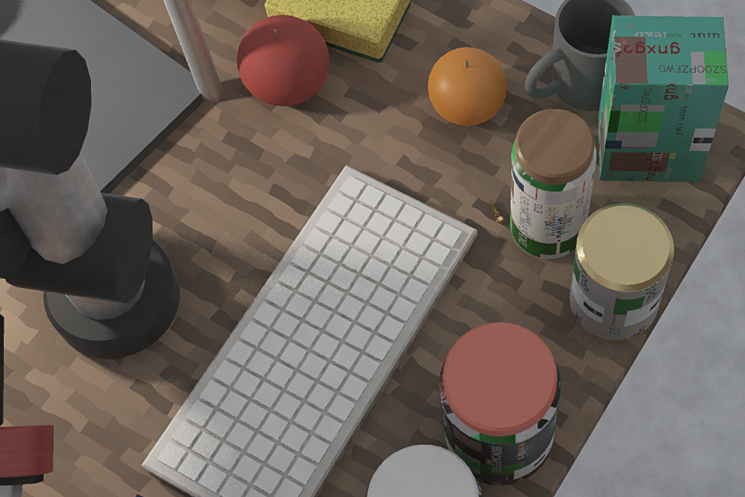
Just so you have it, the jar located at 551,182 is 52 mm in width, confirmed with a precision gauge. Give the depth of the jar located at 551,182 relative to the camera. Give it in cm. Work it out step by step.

Actual span = 5.2 cm, as given
Endpoints: (512, 182), (592, 184)
Span in pixels = √((592 - 512)² + (184 - 182)²) = 80 px
Focal length ≈ 1300 px
Distance = focal length × actual span / span in pixels = 1300 × 5.2 / 80 = 84.5 cm
